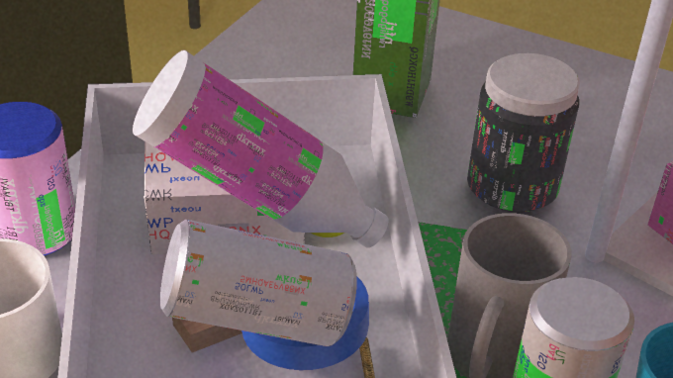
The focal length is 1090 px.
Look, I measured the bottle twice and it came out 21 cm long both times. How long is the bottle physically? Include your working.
Physical span = 21.0 cm (your figure)
So the length is 21.0 cm.
